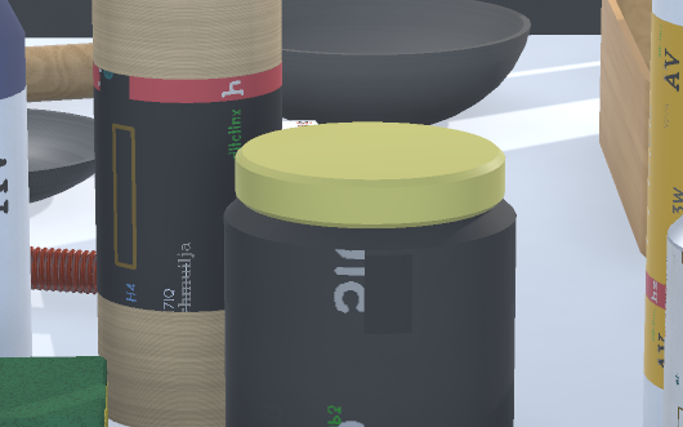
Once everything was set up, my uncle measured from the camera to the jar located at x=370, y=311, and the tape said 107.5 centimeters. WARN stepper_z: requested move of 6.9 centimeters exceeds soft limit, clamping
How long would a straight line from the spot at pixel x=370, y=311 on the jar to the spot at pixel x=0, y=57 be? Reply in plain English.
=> I get 16 centimeters.
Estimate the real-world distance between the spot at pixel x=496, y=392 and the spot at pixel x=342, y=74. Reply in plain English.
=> Straight line: 45.4 centimeters.
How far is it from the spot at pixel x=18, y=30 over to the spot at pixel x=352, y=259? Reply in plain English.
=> Straight line: 15.8 centimeters.
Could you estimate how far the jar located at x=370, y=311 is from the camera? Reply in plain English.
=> That's 107.5 centimeters.
